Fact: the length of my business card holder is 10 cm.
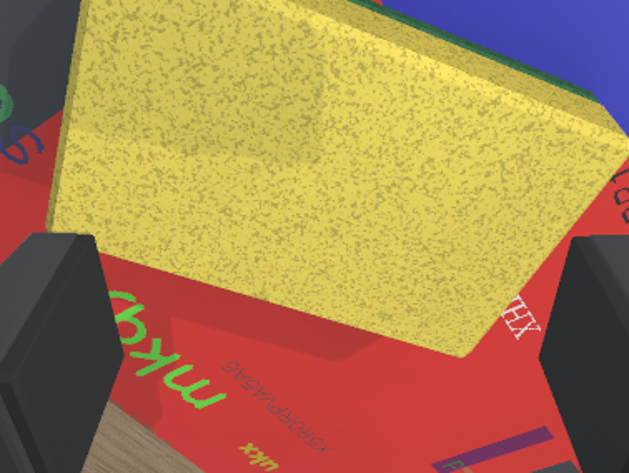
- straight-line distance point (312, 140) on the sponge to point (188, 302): 8.1 cm
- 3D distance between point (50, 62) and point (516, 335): 14.6 cm
